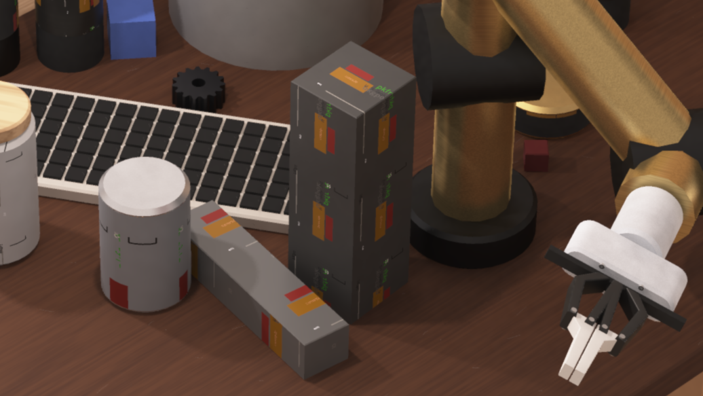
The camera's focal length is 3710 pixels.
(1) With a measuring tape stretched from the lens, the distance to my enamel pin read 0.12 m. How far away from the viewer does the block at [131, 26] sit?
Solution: roughly 3.27 m
